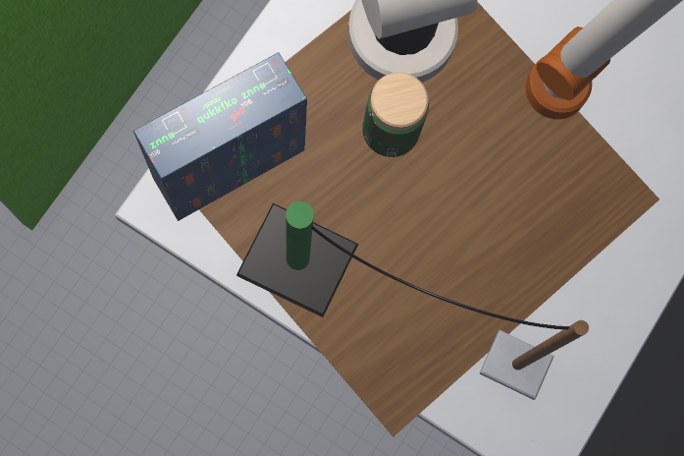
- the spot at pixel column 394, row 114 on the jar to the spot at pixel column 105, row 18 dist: 2.7 ft
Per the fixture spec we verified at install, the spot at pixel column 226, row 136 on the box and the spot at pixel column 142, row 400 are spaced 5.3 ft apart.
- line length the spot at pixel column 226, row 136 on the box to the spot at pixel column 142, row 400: 5.3 ft
